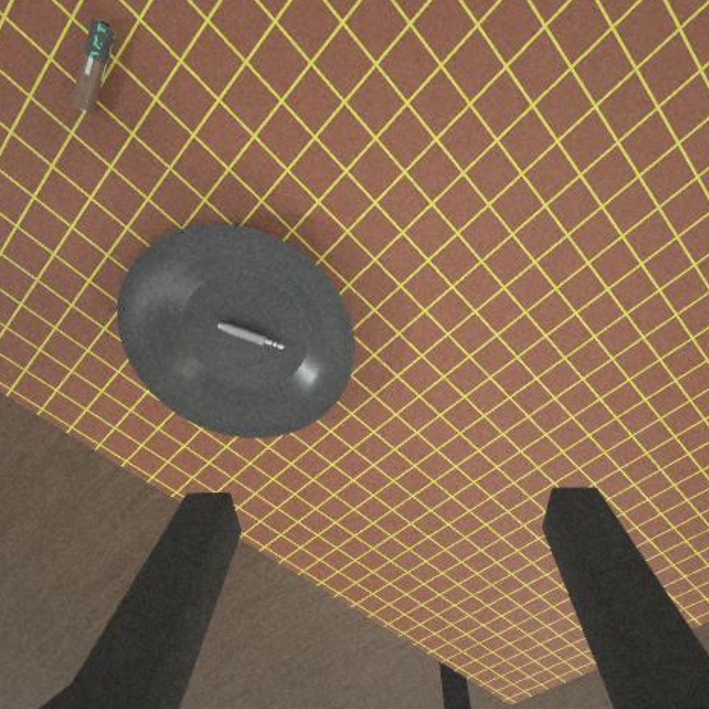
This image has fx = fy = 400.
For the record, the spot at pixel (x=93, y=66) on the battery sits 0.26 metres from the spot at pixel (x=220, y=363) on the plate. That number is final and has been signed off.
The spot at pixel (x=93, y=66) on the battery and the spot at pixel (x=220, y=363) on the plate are 0.26 metres apart.
